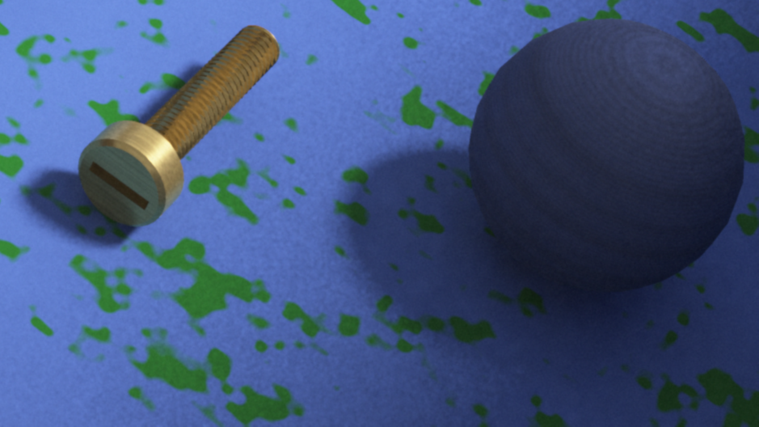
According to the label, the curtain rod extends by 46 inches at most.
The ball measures 1.6 inches across.
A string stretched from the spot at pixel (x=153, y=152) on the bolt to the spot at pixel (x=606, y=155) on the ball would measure 2.7 inches.
